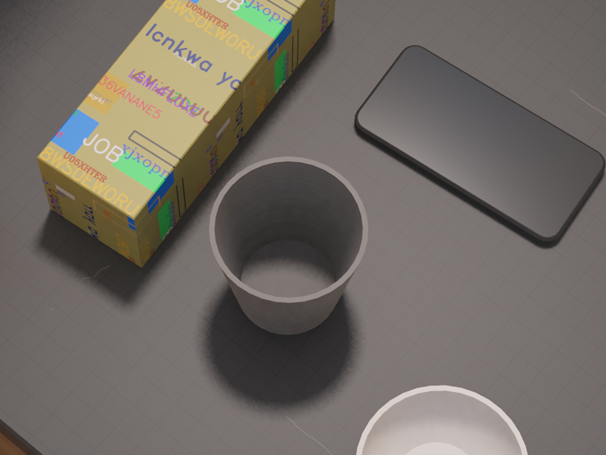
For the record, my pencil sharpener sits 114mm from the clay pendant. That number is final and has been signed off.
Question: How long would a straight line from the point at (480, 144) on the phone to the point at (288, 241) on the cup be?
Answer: approximately 133mm

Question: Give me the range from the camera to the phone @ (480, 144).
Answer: approximately 1142mm

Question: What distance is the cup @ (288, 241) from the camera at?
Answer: approximately 1119mm

